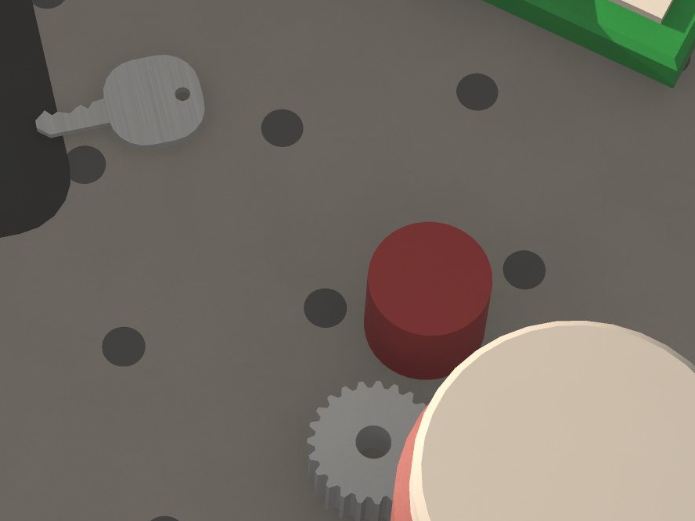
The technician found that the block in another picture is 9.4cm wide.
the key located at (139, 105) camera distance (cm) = 97
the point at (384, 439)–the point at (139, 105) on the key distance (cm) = 11
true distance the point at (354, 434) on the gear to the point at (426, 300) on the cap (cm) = 4
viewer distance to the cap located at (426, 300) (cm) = 92
